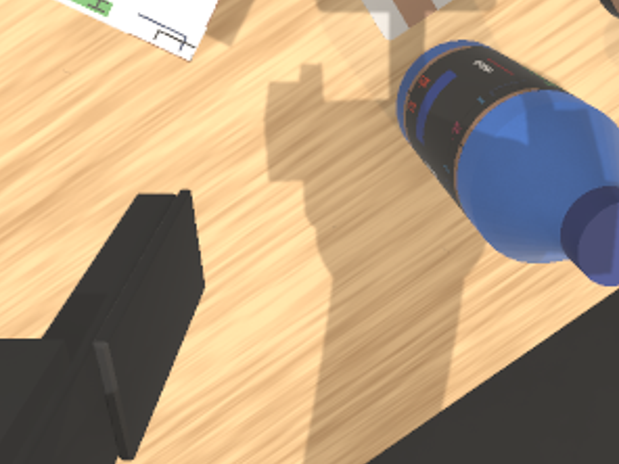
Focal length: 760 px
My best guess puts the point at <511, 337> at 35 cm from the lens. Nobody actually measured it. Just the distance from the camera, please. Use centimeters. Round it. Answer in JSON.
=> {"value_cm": 45}
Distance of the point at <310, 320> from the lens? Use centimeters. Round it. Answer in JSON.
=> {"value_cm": 43}
